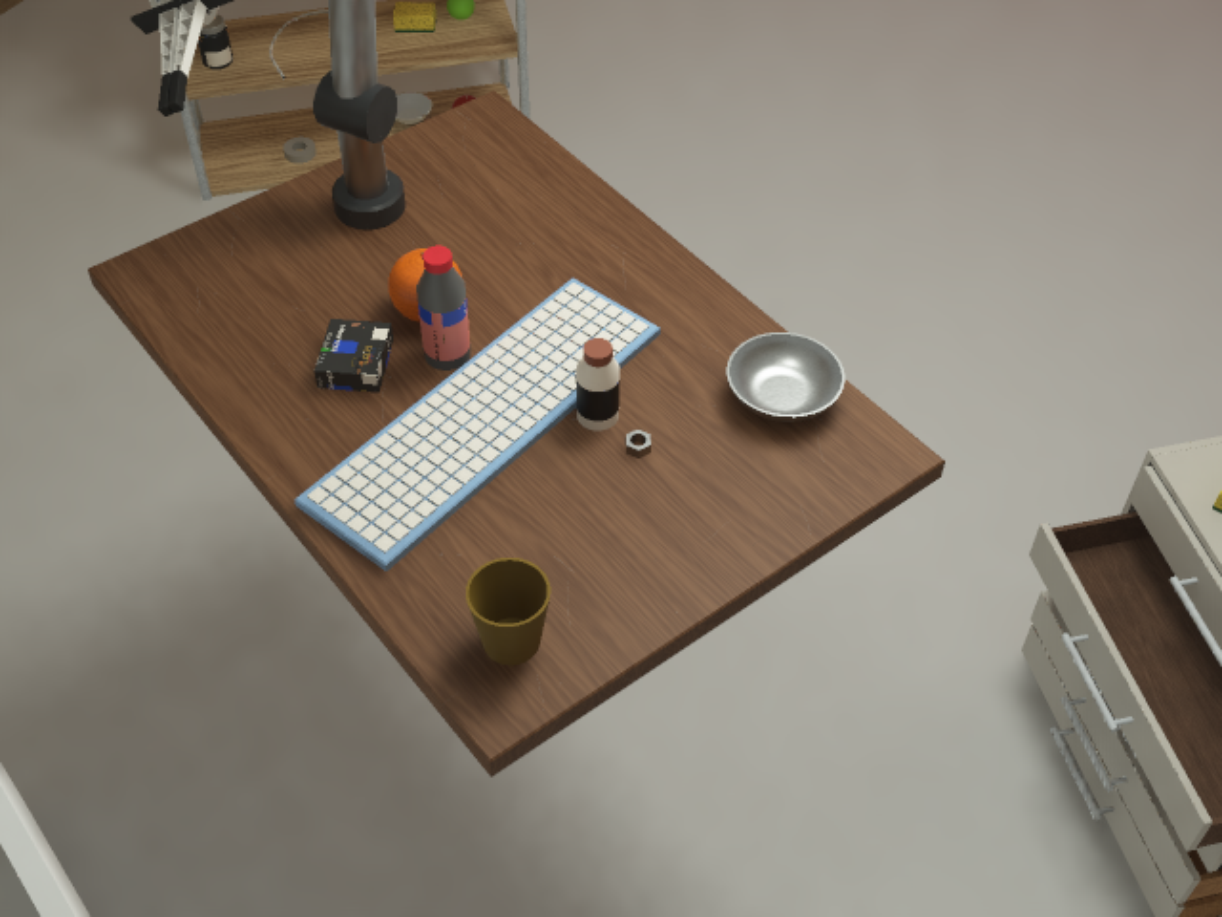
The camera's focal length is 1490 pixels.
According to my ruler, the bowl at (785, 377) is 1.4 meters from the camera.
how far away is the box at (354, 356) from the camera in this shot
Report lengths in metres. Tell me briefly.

The camera is separated from the box at (354, 356) by 1.38 meters.

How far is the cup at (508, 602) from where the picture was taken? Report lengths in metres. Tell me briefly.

Measured from the camera, the cup at (508, 602) is 1.21 meters away.

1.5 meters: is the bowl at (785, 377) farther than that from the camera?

No

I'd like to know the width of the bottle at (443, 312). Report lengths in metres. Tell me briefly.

For the bottle at (443, 312), the width is 0.04 meters.

